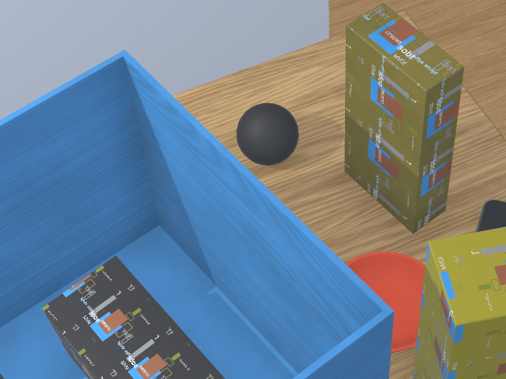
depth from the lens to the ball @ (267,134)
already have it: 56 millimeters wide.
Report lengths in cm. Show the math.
True span: about 5.6 cm (given)
Edges: (236, 133), (298, 133)
Span in the image = 298 - 236 = 62 px
Focal length: about 1130 px
Depth = focal length * true span / span in the image = 1130 * 5.6 / 62 = 102.1 cm
